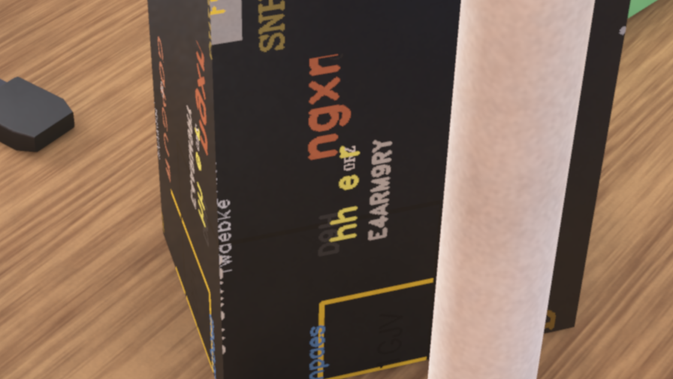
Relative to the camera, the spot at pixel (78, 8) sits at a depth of 18 inches.
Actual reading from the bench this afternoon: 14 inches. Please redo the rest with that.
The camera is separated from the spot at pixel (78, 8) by 14 inches.
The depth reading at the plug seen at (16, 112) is 12 inches.
